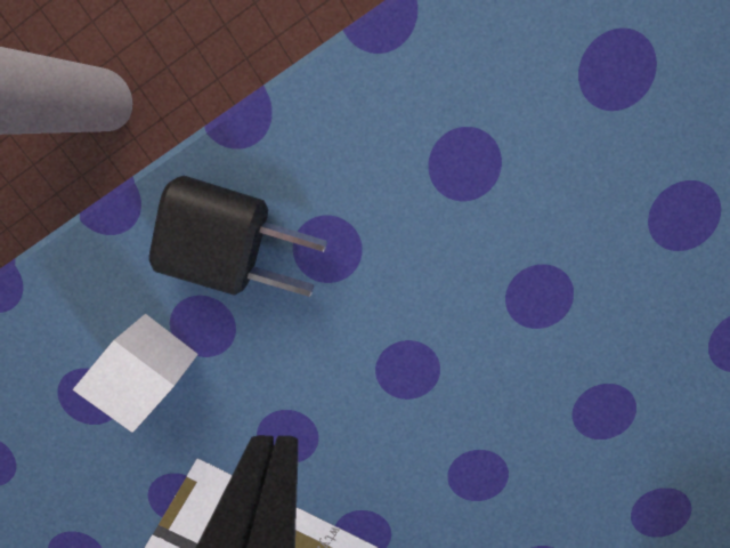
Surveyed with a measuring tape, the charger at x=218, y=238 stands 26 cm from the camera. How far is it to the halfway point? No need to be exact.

13 cm

